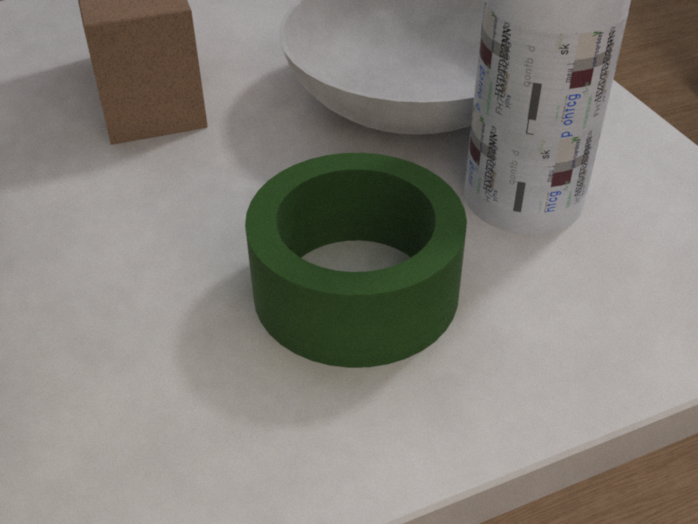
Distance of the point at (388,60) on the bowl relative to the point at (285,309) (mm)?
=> about 271 millimetres
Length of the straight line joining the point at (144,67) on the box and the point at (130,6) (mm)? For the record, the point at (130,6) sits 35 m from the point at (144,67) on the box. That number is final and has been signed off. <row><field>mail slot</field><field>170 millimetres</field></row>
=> That 35 m doesn't fit this picture. I'd estimate 35 millimetres.
